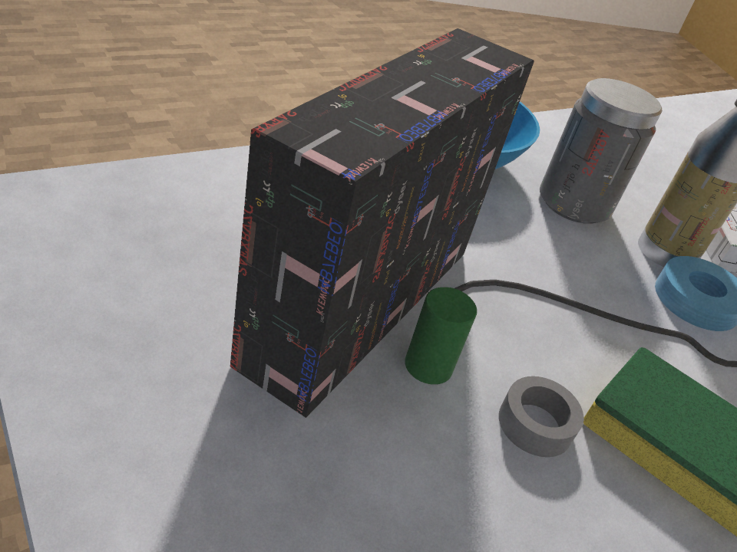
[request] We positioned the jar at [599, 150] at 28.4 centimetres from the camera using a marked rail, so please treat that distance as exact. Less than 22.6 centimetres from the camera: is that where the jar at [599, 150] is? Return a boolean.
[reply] false
